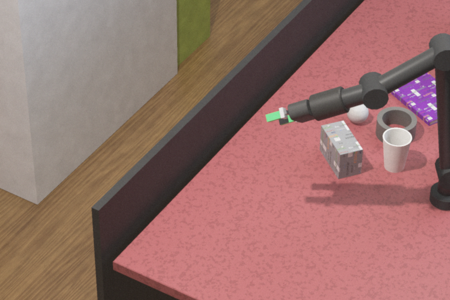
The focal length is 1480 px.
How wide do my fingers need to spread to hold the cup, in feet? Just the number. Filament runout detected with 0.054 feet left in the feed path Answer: 0.2
